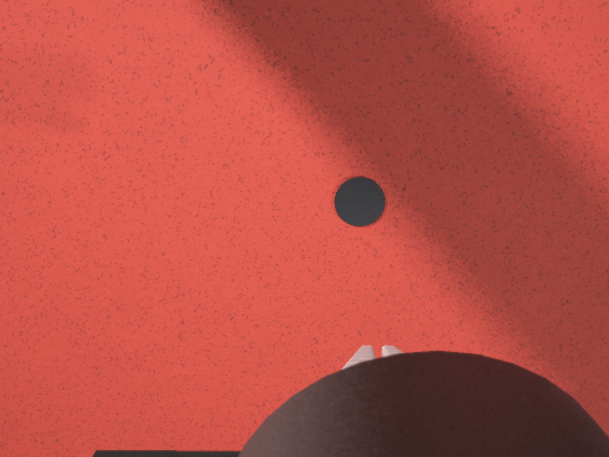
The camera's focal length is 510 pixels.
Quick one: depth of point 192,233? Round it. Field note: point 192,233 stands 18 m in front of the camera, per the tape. I think there's been a mix-up: it looks like 0.25 m, not 18 m.
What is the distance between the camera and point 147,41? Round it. About 0.22 m
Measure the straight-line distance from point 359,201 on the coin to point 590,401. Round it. About 0.17 m
